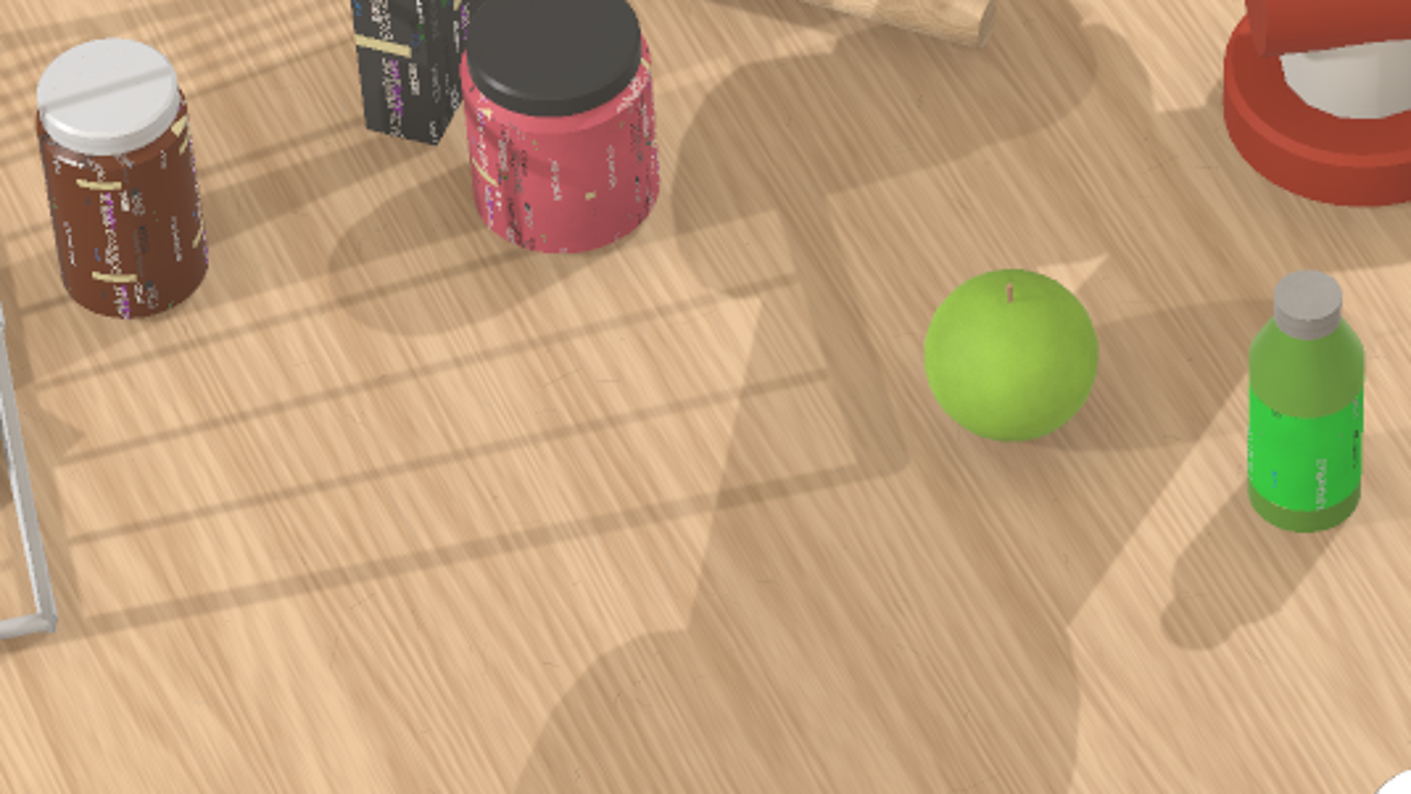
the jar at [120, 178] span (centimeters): 13
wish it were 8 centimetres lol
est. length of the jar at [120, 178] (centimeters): 13
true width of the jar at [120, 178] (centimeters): 7
